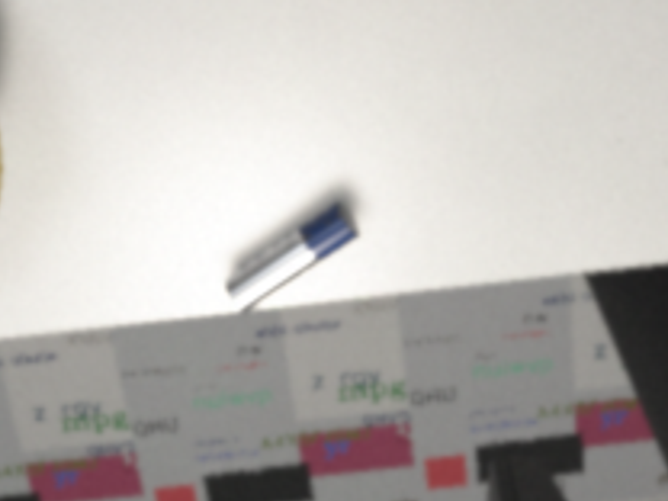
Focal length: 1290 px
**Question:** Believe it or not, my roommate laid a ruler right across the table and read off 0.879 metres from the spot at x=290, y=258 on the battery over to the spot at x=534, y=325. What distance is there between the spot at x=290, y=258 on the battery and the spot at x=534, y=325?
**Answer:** 0.879 metres

